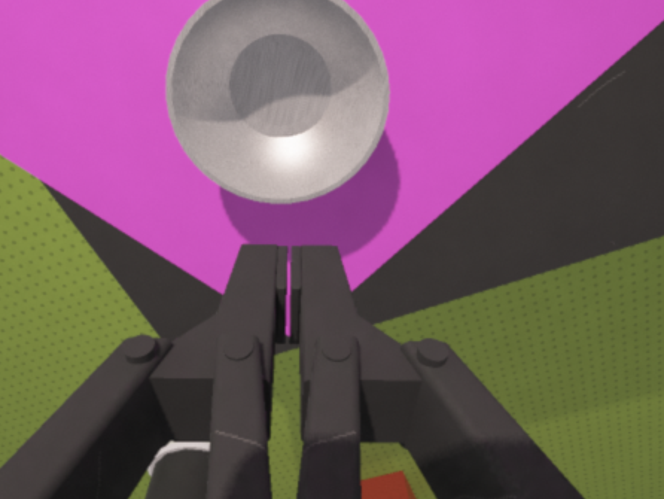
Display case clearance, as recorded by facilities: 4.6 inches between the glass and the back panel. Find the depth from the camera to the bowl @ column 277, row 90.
9.6 inches.
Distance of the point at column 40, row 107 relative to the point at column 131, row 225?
3.7 inches.
